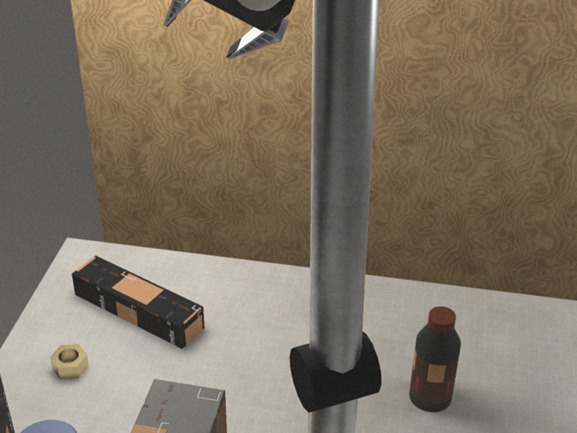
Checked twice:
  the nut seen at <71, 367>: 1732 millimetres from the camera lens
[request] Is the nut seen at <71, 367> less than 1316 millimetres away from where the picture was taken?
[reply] Nope
